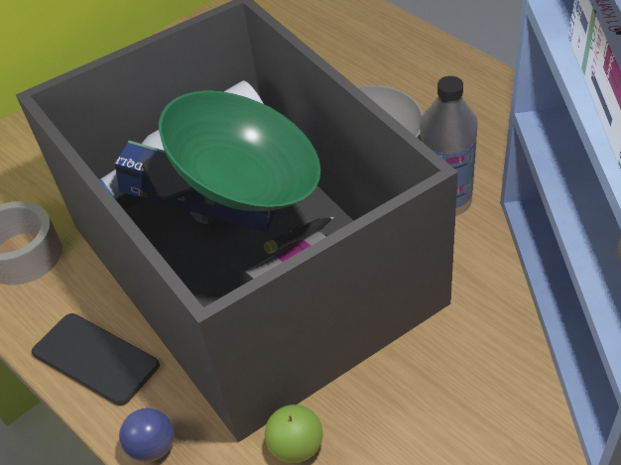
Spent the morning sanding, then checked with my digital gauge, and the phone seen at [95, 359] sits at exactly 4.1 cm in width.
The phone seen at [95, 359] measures 4.1 cm across.
